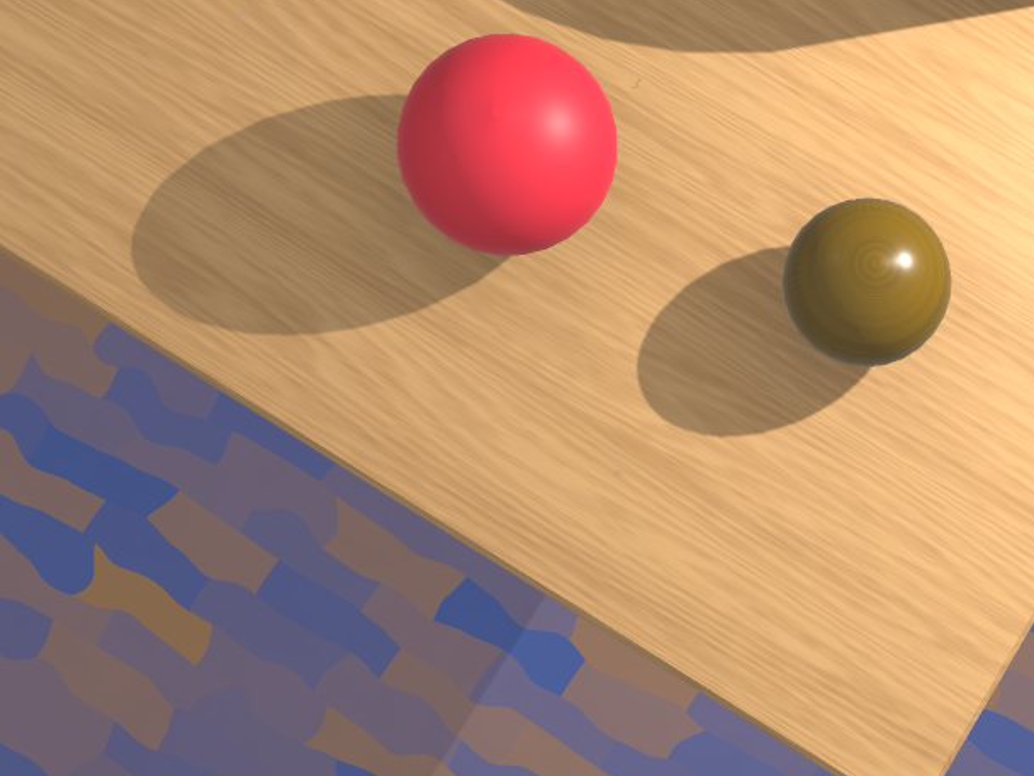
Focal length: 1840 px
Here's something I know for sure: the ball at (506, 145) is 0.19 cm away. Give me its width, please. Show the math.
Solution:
0.19 cm can't be right, so I'll go by the picture.
Depth ≈ 54.3 cm
Edges: (409, 193), (605, 95)
Size in the image = √((605 − 409)² + (193 − 95)²) = 219 px
Real size = depth × size in the image ÷ focal length = 54.3 × 219 ÷ 1840 = 6.5 cm
